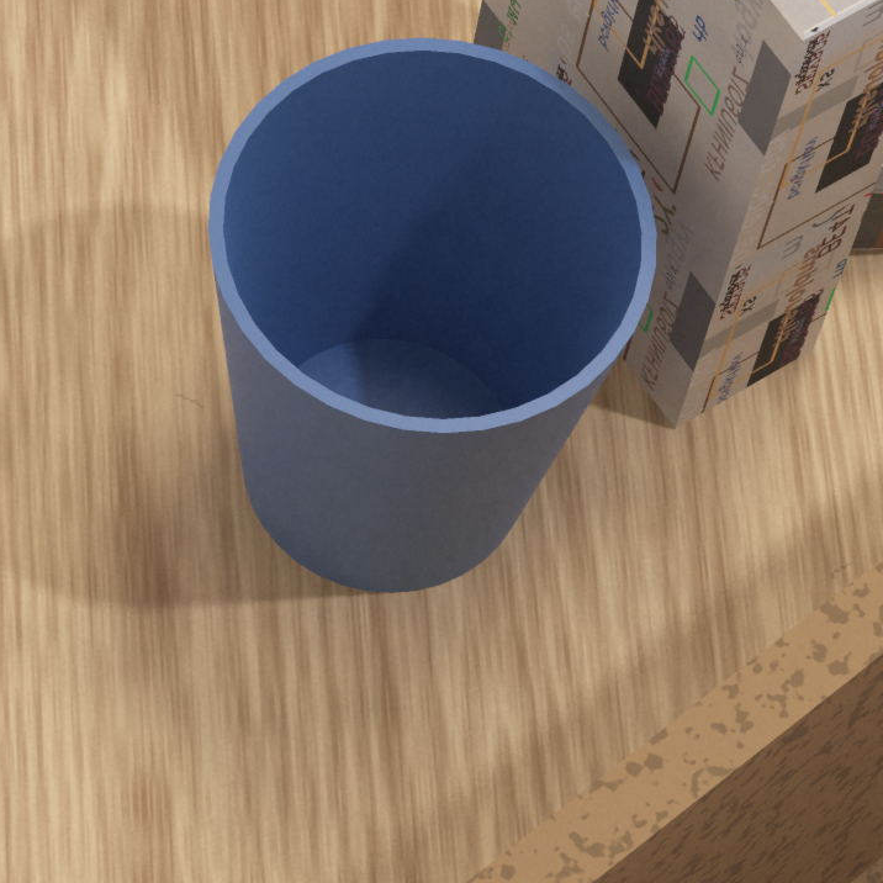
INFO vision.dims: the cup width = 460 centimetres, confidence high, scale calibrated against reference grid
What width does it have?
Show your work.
460 centimetres can't be right, so I'll go by the picture.
Distance from the camera: about 93.4 cm
Opposite edges: (223, 341), (653, 278)
Apparent span = sqrt((653 - 223)^2 + (341 - 278)^2) = 435 px
Focal length: about 4690 px
Physical span = distance from the camera * apparent span / focal length = 93.4 * 435 / 4690 = 8.7 cm
